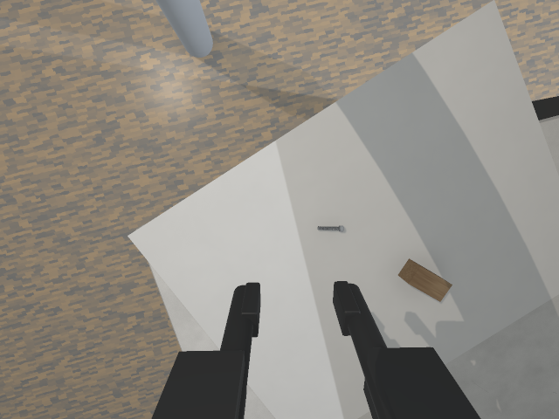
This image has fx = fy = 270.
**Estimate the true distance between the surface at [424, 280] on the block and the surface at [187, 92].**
about 84.6 cm

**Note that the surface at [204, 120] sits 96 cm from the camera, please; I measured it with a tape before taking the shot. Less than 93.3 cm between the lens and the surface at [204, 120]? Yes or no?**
no

